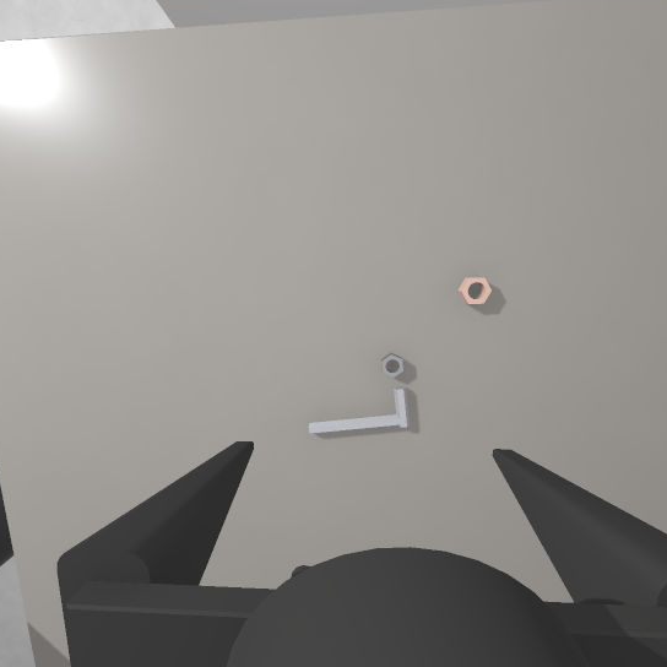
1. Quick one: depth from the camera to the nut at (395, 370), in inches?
11 inches
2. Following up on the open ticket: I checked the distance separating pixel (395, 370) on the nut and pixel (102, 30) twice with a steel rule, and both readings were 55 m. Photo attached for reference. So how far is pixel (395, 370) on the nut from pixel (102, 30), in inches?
It looks closer to 55 inches, so I'd double-check that 55 m.
